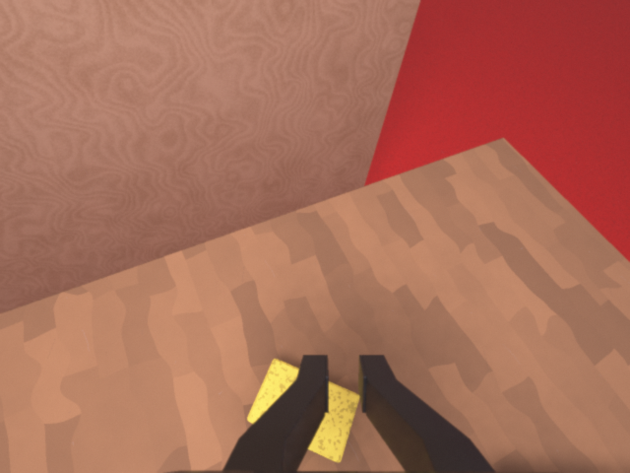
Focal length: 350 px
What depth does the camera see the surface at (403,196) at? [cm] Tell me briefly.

The camera depth at the surface at (403,196) is 47.9 cm.

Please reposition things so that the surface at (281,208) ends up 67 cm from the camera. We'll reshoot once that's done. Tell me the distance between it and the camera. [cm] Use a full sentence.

Seen from the camera, the surface at (281,208) lies at a depth of 97.4 cm.

